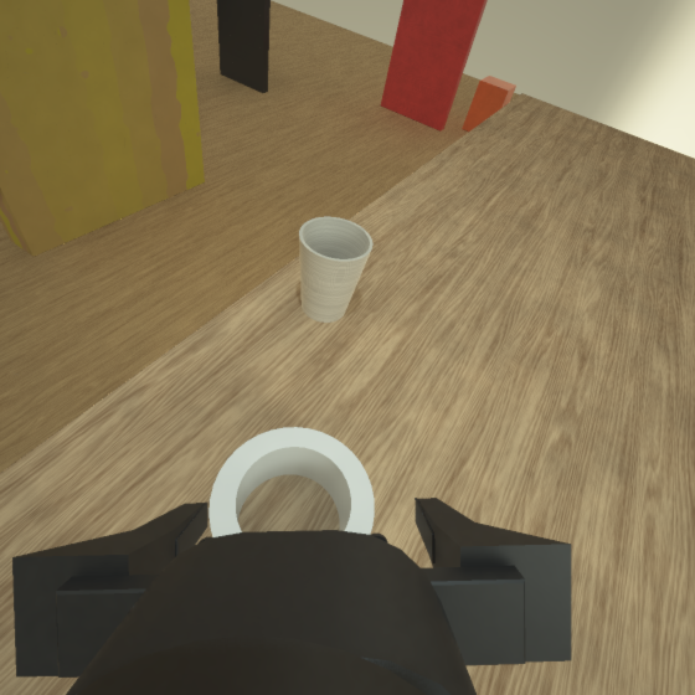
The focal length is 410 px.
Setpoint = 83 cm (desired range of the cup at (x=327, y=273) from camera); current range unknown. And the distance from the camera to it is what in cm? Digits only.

38.7

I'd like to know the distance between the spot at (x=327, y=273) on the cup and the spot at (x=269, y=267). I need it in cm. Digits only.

123.8

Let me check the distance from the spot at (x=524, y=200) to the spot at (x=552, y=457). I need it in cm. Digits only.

52.6

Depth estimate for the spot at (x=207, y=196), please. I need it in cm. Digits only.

180.7

